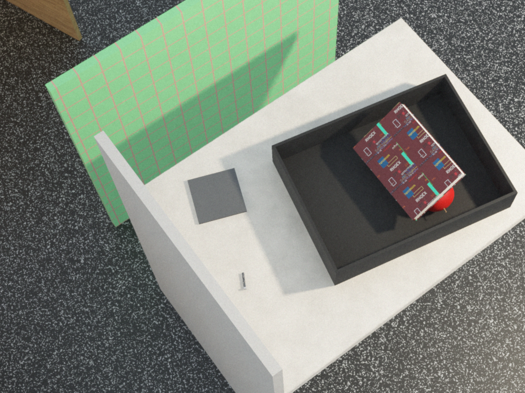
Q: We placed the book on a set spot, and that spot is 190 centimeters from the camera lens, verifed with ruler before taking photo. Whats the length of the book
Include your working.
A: Depth = 190.0 cm (your figure)
Opposite edges: (375, 124), (440, 198)
Span in the image = √((440 − 375)² + (198 − 124)²) = 98 px
Focal length ≈ 960 px
Physical span = depth × span in the image ÷ focal length = 190.0 × 98 ÷ 960 = 19.4 cm
